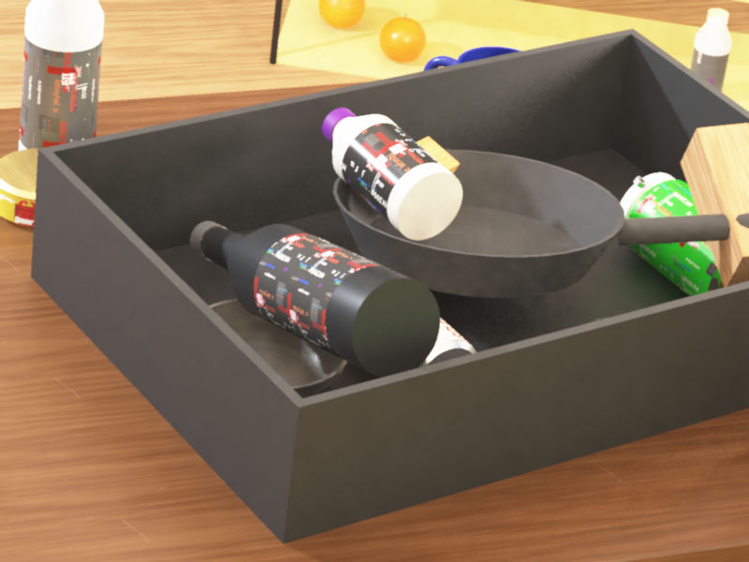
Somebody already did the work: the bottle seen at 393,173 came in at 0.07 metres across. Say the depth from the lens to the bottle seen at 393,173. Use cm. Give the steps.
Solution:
Actual size = 7.0 cm (from the question)
Edge pixels: (363, 198), (414, 140)
Size in pixels = sqrt((414 - 363)^2 + (198 - 140)^2) = 77 px
Focal length ≈ 2980 px
Distance from the camera = focal length * actual size / size in pixels = 2980 * 7.0 / 77 = 270.9 cm
